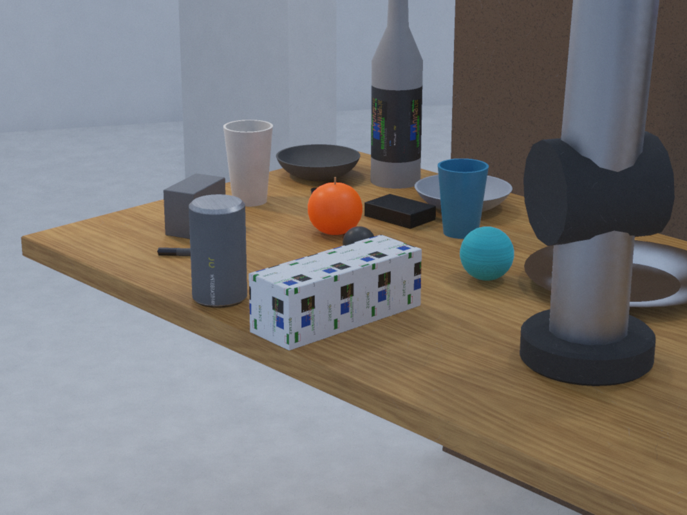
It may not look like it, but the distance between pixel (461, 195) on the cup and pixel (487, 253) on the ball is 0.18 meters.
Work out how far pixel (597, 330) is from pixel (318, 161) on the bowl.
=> 0.84 meters
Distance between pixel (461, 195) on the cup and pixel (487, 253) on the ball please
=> 0.18 meters
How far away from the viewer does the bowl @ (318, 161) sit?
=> 2.23 meters
